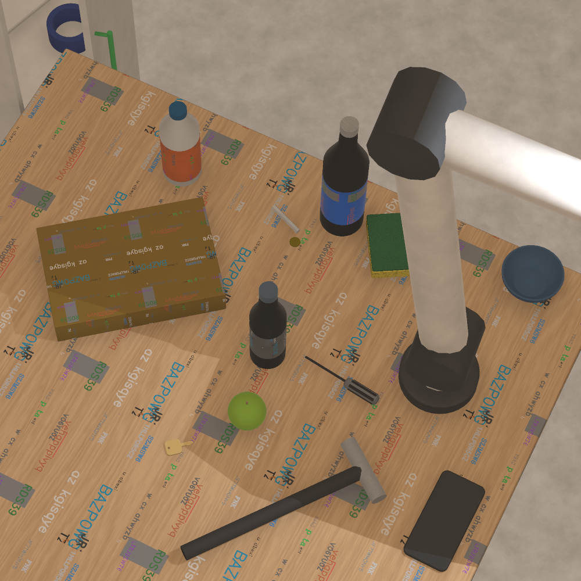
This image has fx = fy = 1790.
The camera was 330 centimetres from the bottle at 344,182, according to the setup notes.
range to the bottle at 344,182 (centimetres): 330
